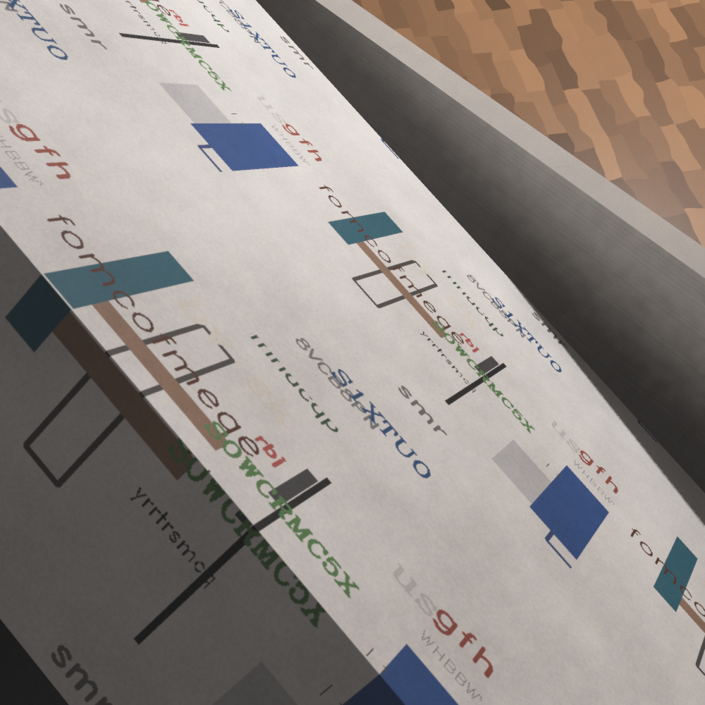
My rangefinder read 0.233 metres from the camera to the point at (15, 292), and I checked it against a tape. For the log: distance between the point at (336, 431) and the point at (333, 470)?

0.014 metres

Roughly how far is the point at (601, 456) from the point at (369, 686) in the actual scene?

0.174 metres

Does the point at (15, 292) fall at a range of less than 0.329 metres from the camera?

yep

